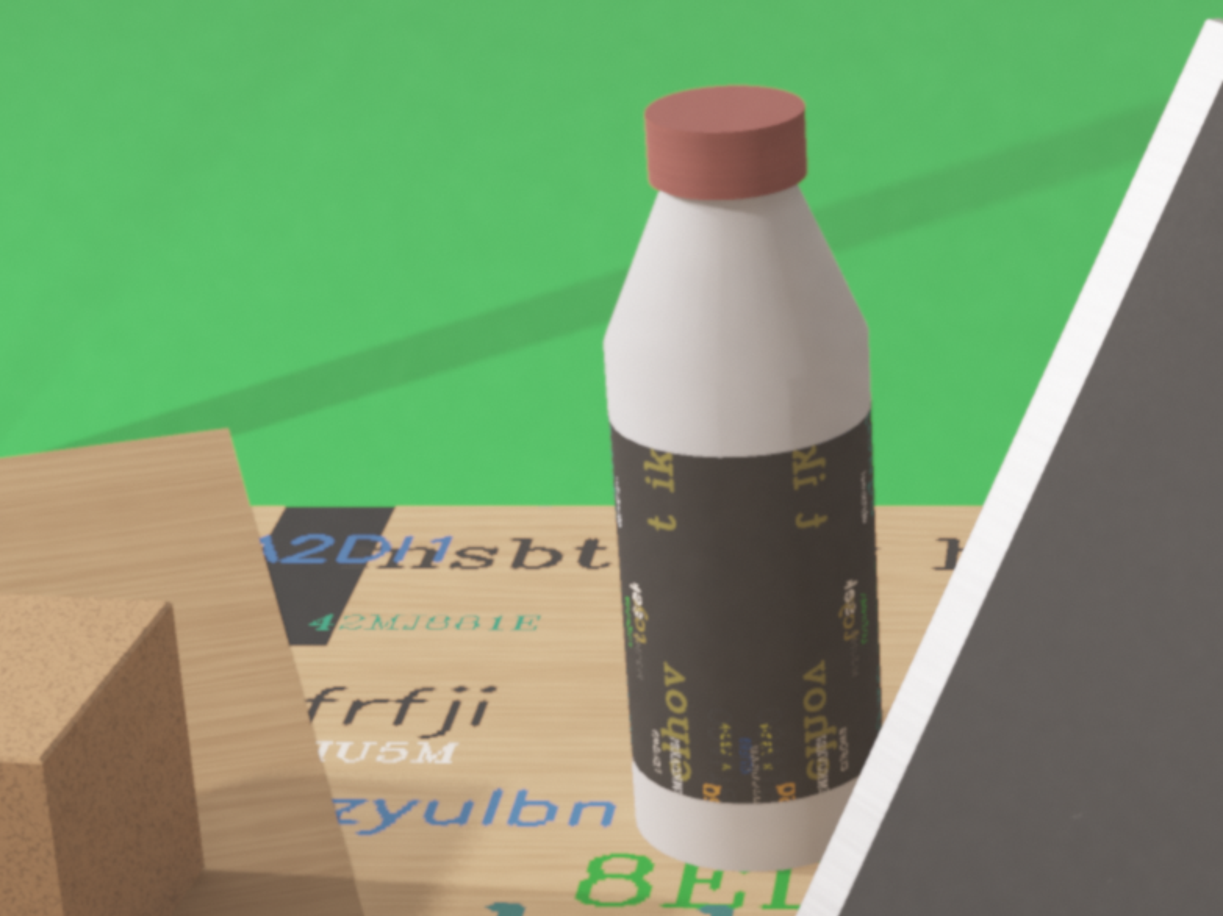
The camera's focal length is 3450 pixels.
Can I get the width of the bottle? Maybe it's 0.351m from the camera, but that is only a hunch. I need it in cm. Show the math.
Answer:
Distance from the camera ≈ 66.0 cm
Edges: (614, 486), (873, 470)
Apparent size = √((873 − 614)² + (486 − 470)²) = 259 px
Real size = distance from the camera × apparent size ÷ focal length = 66.0 × 259 ÷ 3450 = 5.0 cm
